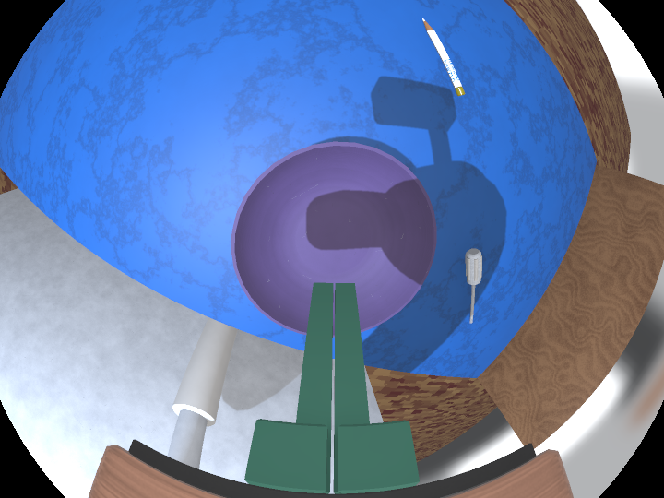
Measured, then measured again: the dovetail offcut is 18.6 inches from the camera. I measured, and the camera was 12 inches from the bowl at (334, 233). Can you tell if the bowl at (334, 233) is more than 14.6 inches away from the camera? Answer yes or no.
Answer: no
